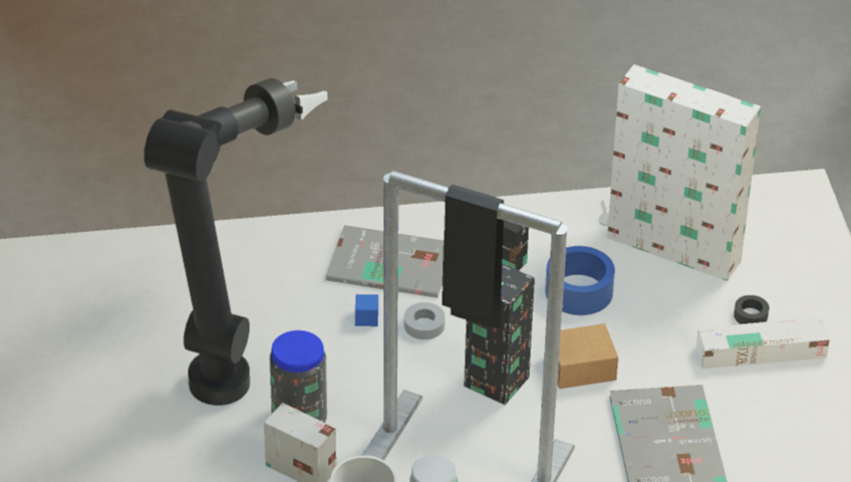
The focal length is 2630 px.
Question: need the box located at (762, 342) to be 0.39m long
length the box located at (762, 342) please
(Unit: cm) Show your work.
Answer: Depth ≈ 382.9 cm
Edges: (696, 348), (828, 337)
Size in pixels = √((828 − 696)² + (348 − 337)²) = 132 px
Real size = depth × size in pixels ÷ focal length = 382.9 × 132 ÷ 2630 = 19.2 cm
